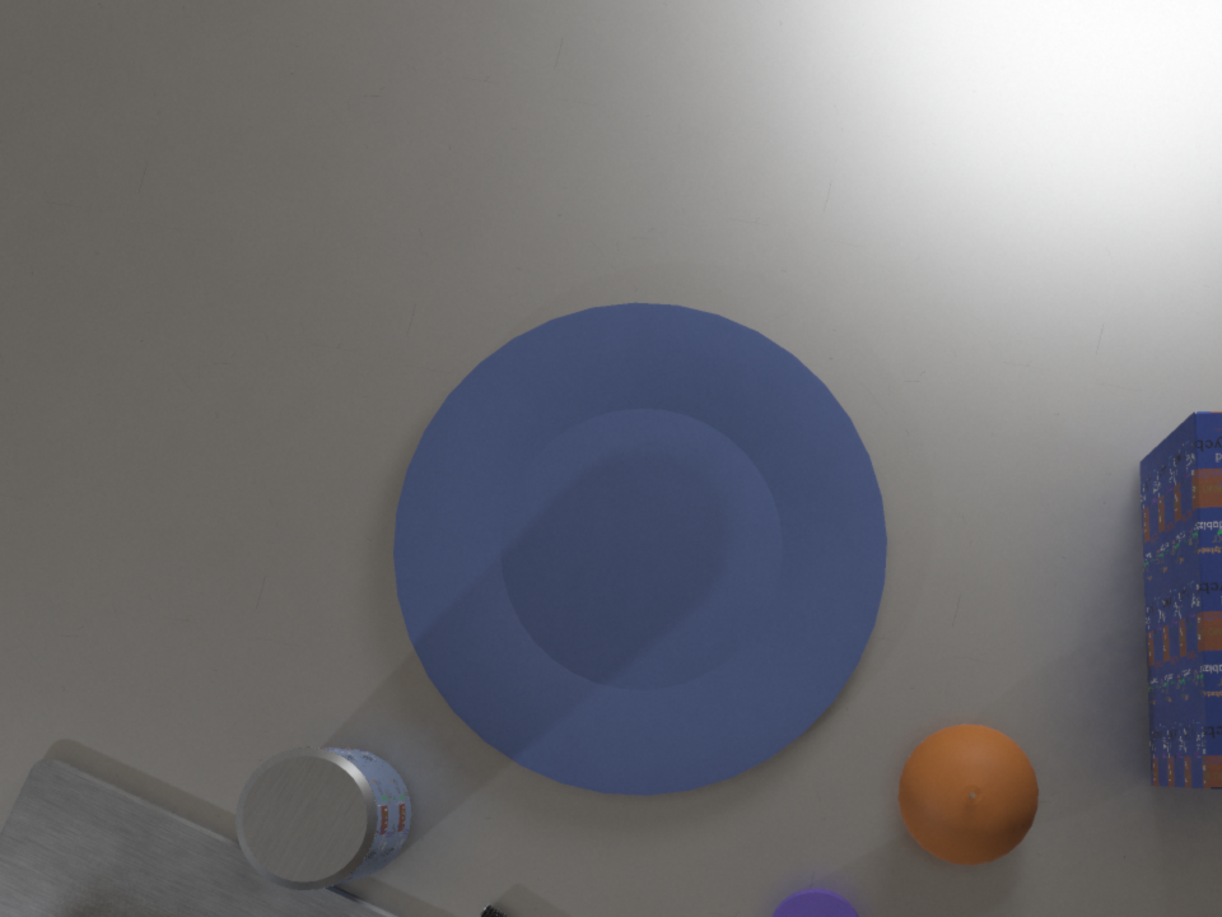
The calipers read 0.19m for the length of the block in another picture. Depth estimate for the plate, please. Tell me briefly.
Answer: Close to 1.46m.
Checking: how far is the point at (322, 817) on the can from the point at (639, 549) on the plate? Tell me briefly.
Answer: Estimated: 0.23m.
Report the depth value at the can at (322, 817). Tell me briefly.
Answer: Looks like 1.33m.
